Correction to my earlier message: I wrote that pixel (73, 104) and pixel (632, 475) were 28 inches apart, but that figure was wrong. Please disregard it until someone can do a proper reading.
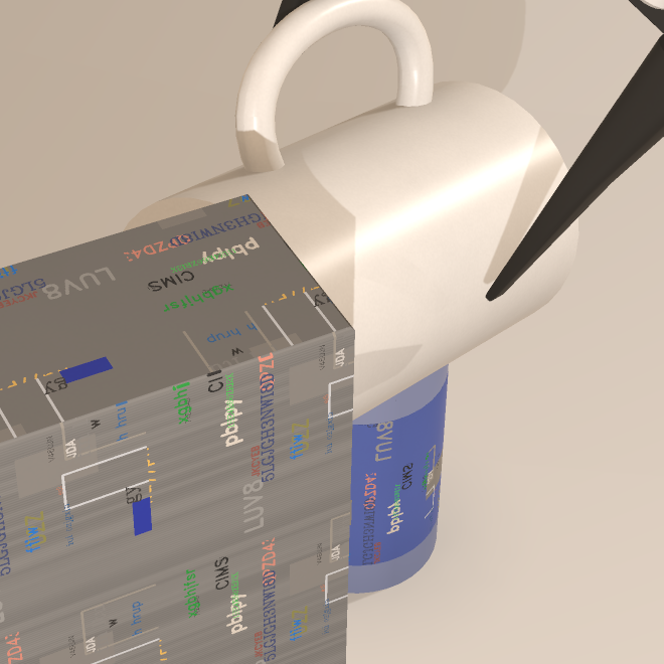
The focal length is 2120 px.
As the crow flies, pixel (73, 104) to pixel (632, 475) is 13.2 inches.
